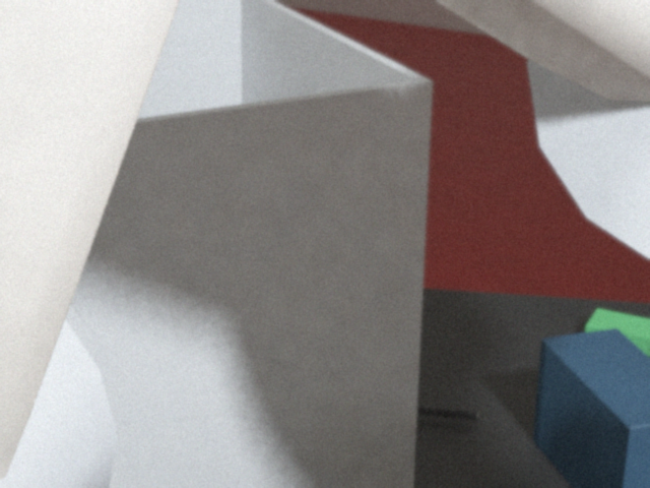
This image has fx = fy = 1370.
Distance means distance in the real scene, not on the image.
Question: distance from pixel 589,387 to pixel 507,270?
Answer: 204 cm.

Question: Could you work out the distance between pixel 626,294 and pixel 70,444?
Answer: 228.1 cm.

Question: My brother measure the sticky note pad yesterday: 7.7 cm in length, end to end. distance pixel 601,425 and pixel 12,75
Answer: 43.8 cm.

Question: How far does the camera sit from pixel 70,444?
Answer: 42.3 cm.

